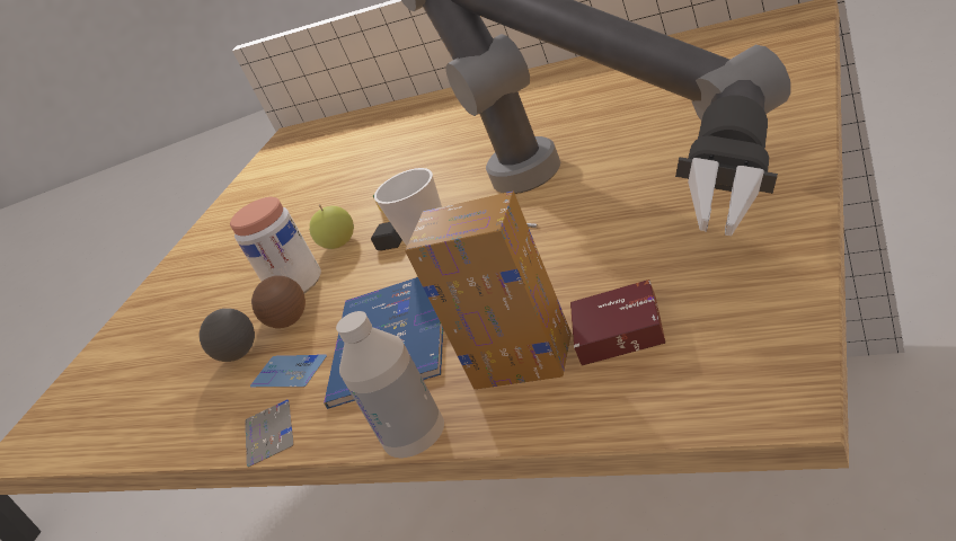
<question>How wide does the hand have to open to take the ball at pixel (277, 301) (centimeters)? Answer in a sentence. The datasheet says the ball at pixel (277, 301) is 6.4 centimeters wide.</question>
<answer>For the ball at pixel (277, 301), the width is 6.4 centimeters.</answer>
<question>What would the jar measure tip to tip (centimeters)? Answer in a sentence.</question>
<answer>Along its longest axis, the jar measures 11.3 centimeters.</answer>
